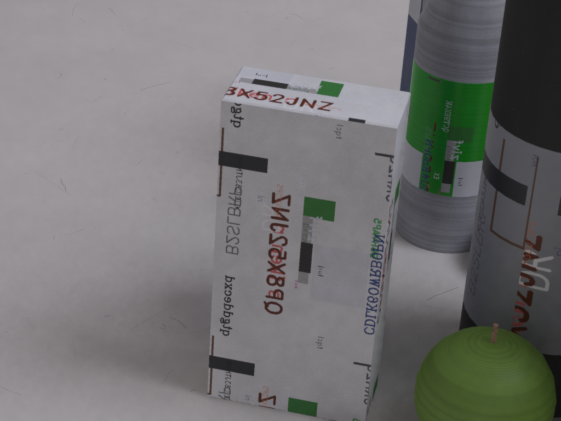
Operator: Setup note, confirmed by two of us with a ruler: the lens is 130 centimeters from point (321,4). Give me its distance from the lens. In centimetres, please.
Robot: 130
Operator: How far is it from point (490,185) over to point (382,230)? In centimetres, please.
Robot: 7.3
